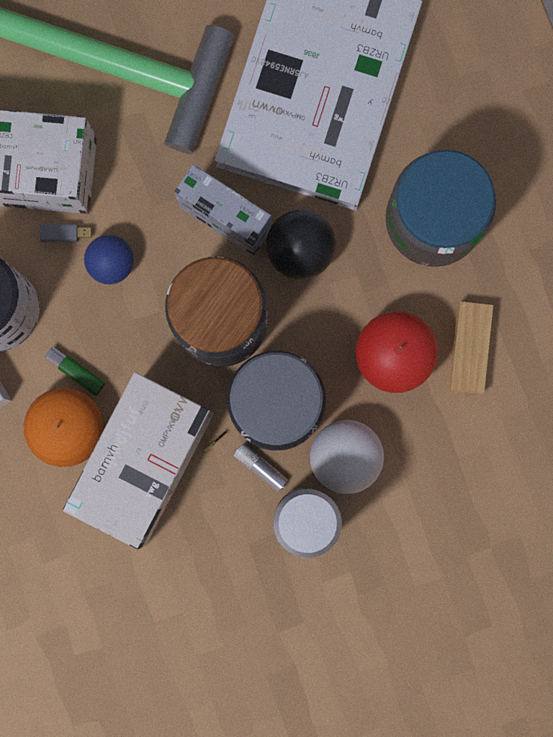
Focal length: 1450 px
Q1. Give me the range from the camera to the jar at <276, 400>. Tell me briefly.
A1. Its depth is about 116.5 cm.

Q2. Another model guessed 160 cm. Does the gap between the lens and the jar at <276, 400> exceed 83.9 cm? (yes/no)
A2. Yes.

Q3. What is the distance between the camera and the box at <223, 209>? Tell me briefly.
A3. Looks like 119.9 cm.

